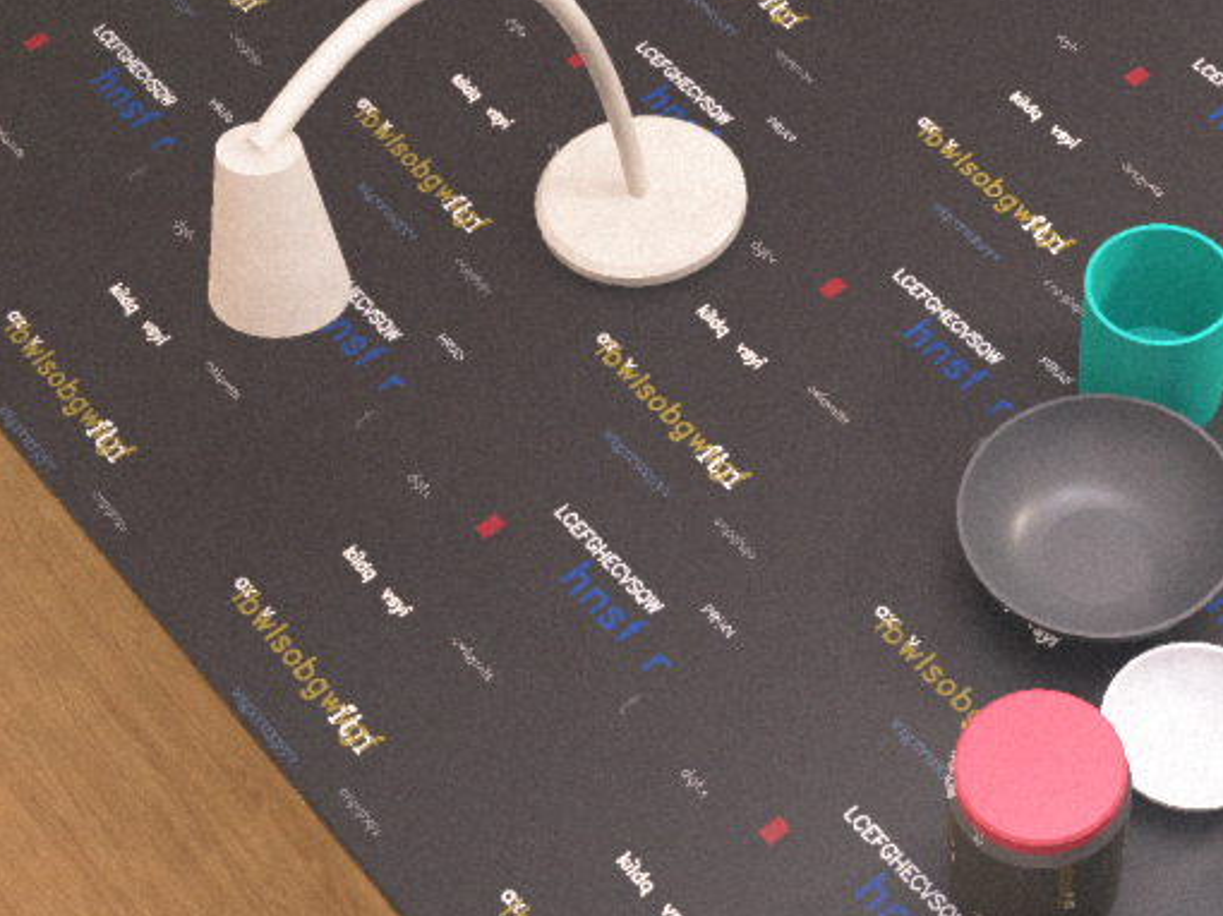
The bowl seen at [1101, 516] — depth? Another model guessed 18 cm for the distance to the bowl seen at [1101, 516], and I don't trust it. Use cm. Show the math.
Actual span ~ 15.1 cm
Opposite edges: (1007, 422), (1195, 610)
Span in pixels = sqrt((1195 - 1007)**2 + (610 - 422)**2) = 266 px
Focal length ~ 2230 px
Distance = focal length * actual span / span in pixels = 2230 * 15.1 / 266 = 126.6 cm
